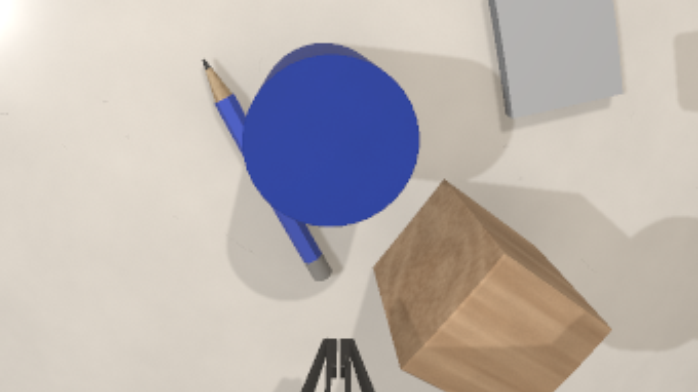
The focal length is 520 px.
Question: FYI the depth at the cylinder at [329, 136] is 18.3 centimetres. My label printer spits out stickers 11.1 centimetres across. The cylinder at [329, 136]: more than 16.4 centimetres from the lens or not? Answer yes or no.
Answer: yes

